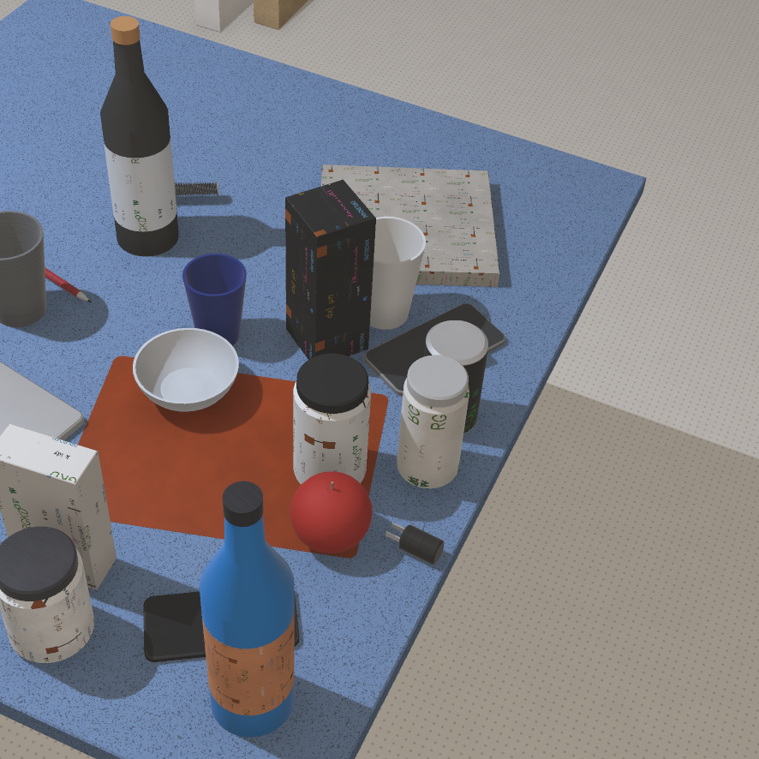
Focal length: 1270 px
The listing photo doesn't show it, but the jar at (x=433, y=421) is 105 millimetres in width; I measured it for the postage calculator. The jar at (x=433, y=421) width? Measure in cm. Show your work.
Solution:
Real size = 10.5 cm, as given
Answer: 10.5 cm
